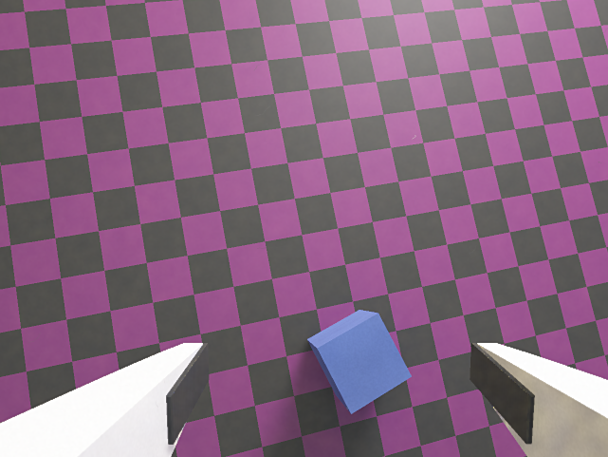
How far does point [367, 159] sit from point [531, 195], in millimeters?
I'd say 86 mm.
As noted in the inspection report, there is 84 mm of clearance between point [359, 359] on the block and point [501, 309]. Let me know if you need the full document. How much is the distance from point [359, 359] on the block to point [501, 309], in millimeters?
I get 84 mm.
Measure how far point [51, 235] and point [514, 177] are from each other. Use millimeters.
215 mm
